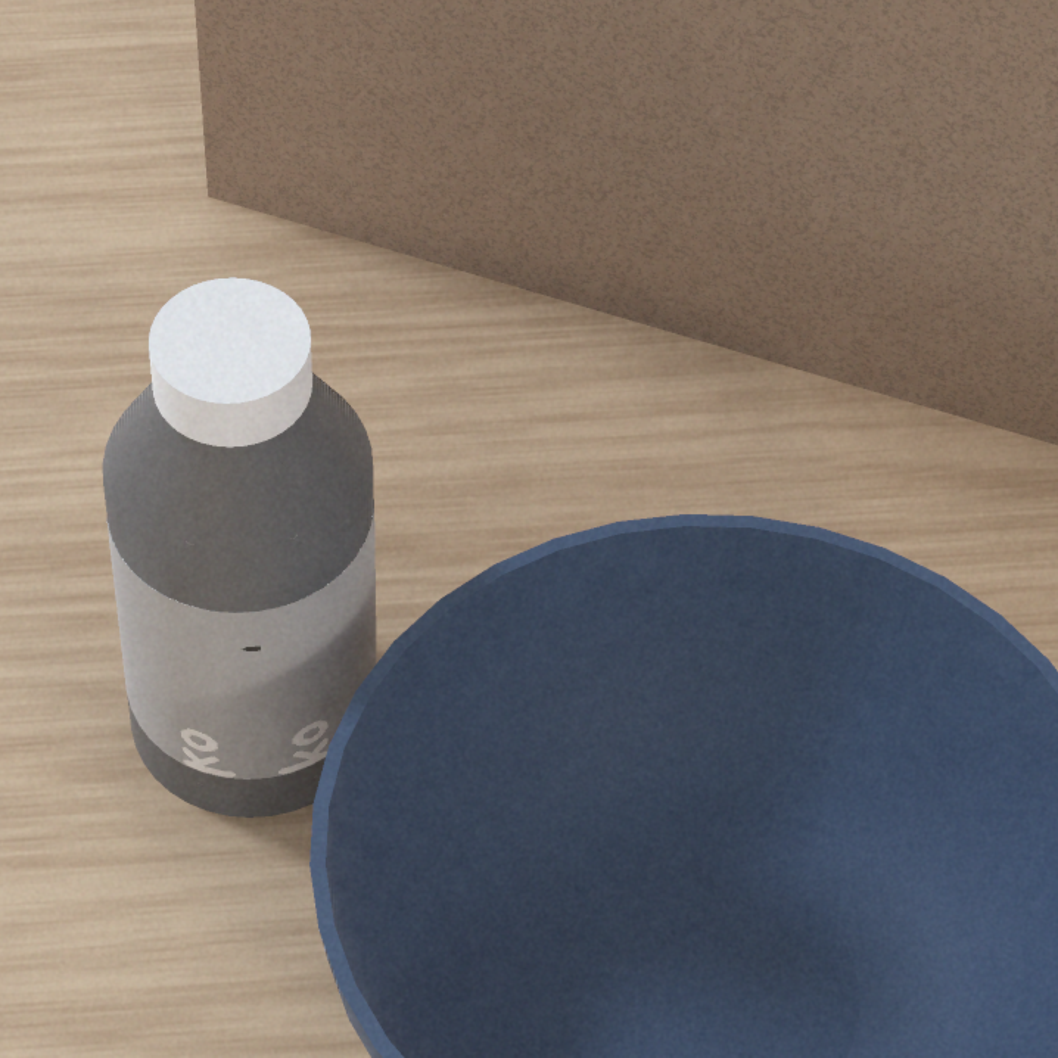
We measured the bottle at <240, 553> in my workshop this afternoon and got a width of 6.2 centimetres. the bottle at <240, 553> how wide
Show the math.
Physical span ≈ 6.2 cm (as stated)
Answer: 6.2 cm
